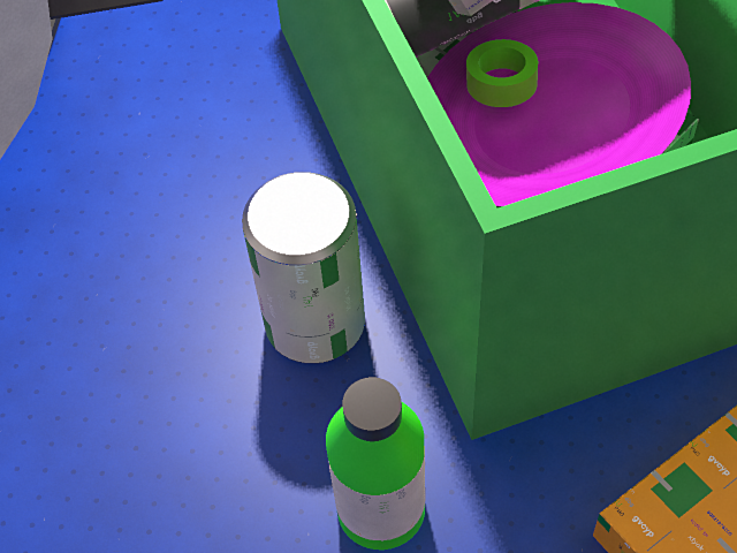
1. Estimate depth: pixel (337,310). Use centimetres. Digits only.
73.7
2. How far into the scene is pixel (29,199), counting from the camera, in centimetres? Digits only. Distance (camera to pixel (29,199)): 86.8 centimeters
86.8
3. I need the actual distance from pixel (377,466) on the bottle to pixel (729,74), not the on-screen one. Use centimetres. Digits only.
37.8
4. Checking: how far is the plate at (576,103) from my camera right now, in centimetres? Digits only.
82.2
